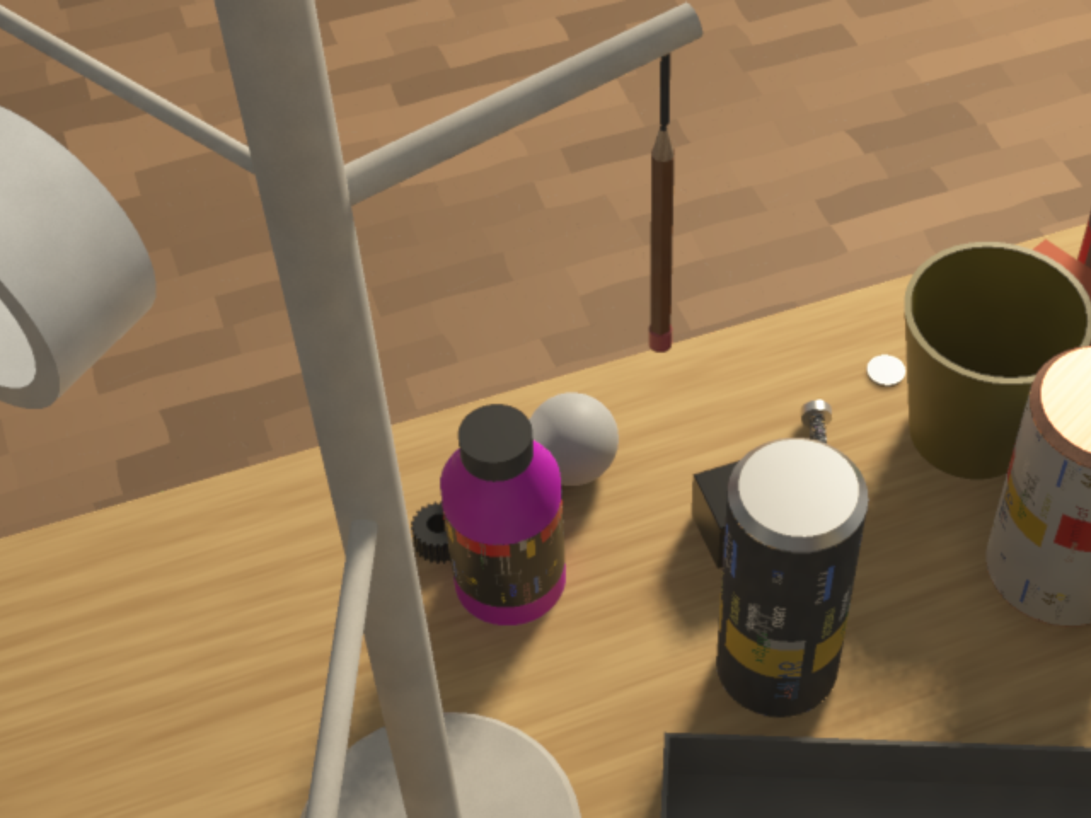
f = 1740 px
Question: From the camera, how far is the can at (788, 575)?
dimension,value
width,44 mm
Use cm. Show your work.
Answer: Actual size ≈ 4.4 cm (your figure)
Edges: (723, 573), (852, 582)
Size in pixels = sqrt((852 - 723)^2 + (582 - 573)^2) = 129 px
Depth = focal length * actual size / size in pixels = 1740 * 4.4 / 129 = 59.3 cm
